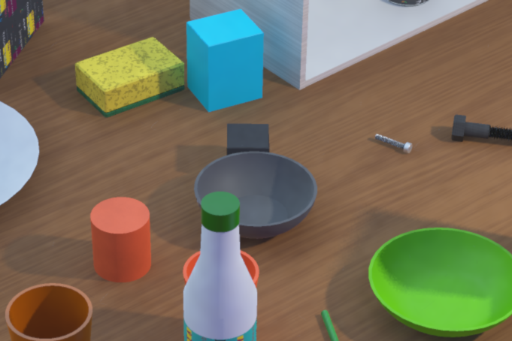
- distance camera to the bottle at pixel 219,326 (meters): 1.2
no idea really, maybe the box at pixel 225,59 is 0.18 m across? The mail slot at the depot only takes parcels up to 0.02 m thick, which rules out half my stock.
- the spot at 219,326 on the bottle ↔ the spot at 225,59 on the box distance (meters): 0.5
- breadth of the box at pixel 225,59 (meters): 0.08
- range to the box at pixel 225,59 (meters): 1.62
